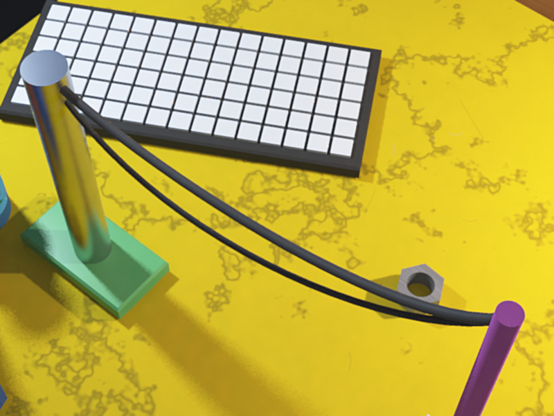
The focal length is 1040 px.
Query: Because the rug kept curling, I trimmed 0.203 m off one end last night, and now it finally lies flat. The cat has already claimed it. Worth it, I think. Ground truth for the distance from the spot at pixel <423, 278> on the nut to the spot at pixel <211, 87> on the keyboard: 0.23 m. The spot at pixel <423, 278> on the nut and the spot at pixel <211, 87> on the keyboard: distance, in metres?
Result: 0.23
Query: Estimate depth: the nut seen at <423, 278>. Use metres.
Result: 0.739
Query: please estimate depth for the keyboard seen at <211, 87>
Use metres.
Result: 0.824
